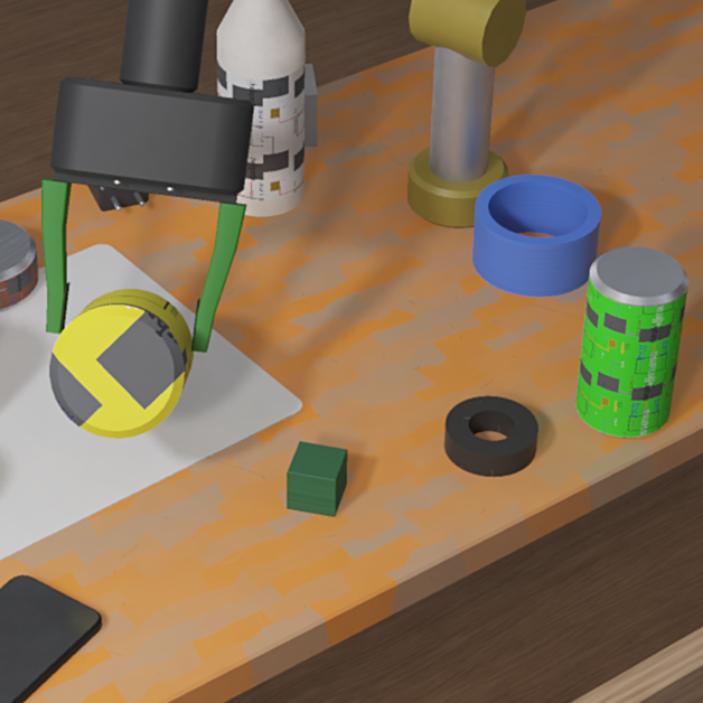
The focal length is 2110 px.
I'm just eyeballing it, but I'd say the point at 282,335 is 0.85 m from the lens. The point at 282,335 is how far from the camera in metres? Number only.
1.55

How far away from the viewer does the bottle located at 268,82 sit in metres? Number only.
1.6

